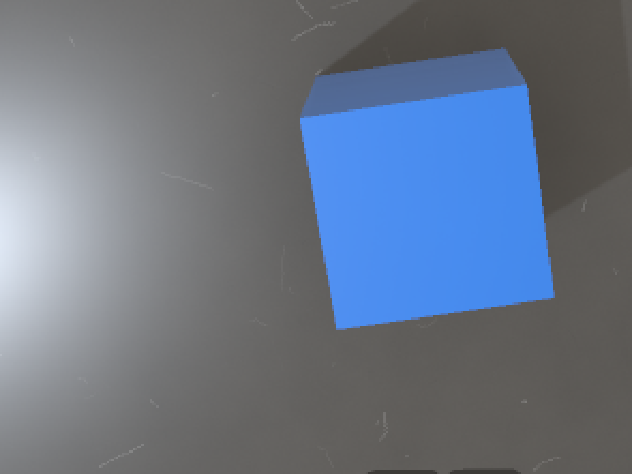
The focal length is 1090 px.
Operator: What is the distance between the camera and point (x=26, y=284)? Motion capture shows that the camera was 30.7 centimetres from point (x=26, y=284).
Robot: 30.7 centimetres
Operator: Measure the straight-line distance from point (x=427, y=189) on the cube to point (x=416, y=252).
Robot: 1.5 centimetres
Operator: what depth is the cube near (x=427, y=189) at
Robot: 23.9 centimetres
